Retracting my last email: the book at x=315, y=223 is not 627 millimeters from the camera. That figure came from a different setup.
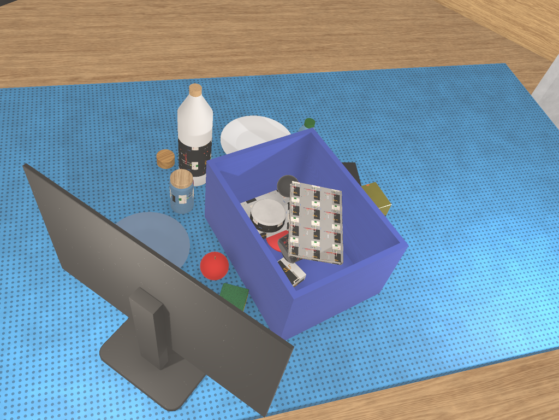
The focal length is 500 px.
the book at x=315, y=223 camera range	1146 millimeters
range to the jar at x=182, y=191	1268 millimeters
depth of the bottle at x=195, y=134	1254 millimeters
